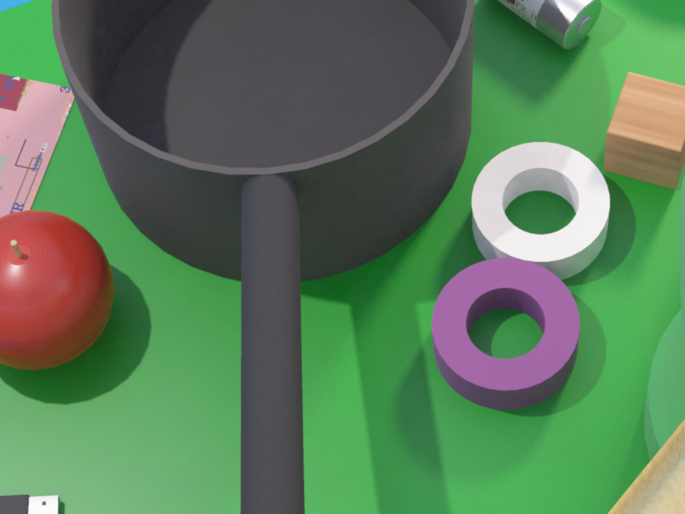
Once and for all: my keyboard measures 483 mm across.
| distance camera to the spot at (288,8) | 945 mm |
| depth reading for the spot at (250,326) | 757 mm |
